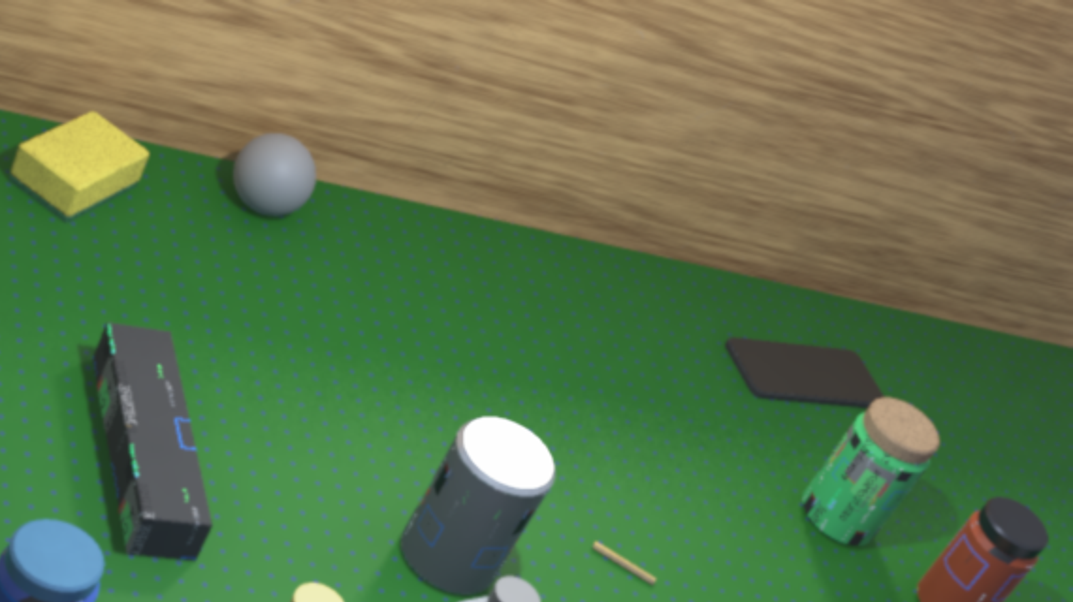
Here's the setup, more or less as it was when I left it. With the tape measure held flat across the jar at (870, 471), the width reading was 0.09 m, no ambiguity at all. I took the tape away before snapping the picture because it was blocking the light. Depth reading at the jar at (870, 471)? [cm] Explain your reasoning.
True size ~ 9.0 cm (from the question)
Opposite edges: (836, 447), (904, 496)
Size in pixels = sqrt((904 - 836)**2 + (496 - 447)**2) = 84 px
Focal length ~ 2090 px
Depth = focal length * true size / size in pixels = 2090 * 9.0 / 84 = 223.9 cm
